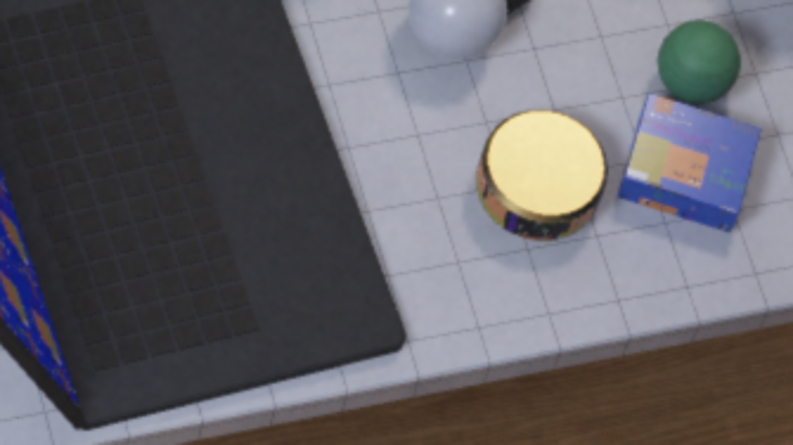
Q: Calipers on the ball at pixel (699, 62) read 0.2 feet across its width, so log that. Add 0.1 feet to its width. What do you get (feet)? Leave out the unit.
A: 0.3
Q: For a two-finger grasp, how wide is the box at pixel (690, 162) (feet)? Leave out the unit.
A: 0.3
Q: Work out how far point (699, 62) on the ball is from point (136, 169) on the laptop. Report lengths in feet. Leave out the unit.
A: 1.4
